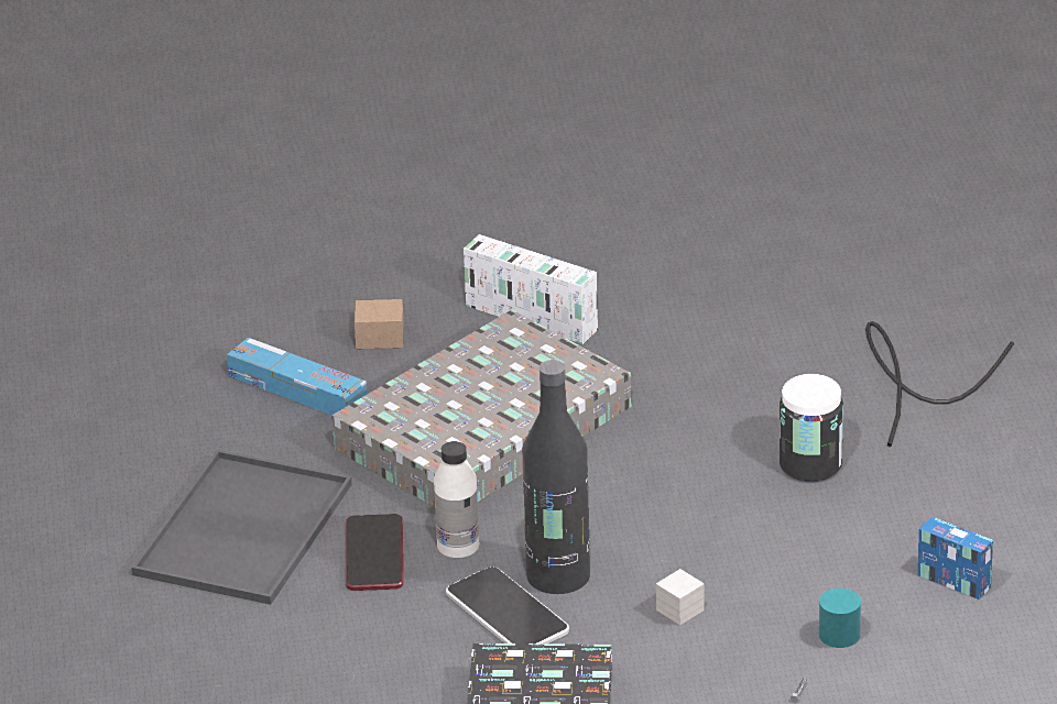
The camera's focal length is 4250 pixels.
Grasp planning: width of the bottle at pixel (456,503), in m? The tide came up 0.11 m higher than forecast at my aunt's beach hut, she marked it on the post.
0.05
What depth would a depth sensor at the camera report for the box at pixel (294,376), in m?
5.34
